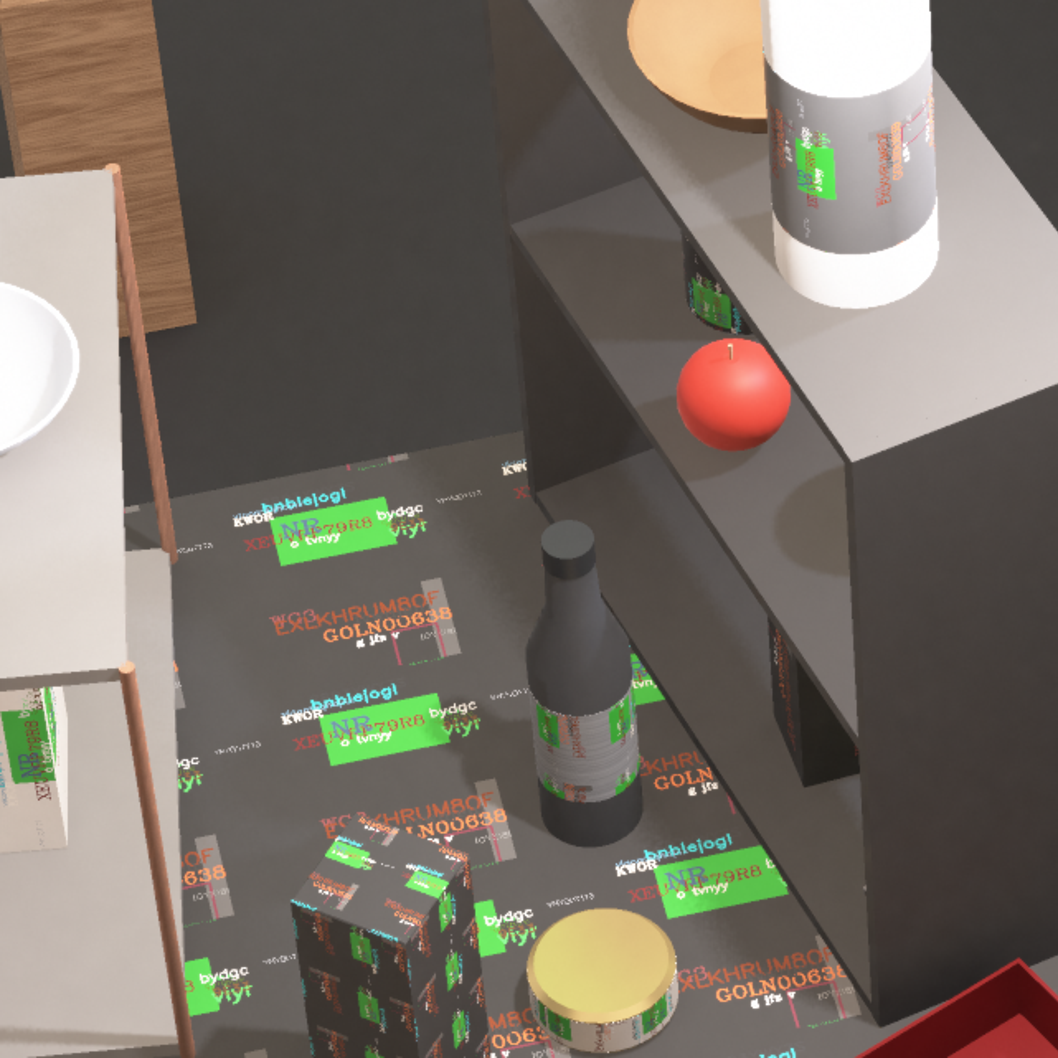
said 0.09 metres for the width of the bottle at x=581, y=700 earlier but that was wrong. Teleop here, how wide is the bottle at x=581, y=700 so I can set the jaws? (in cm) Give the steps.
Distance ≈ 415.0 cm
Edges: (528, 688), (632, 678)
Span in pixels = √((632 - 528)² + (688 - 678)²) = 104 px
Focal length ≈ 7260 px
True span = distance · span in pixels / focal length = 415.0 · 104 / 7260 = 5.9 cm
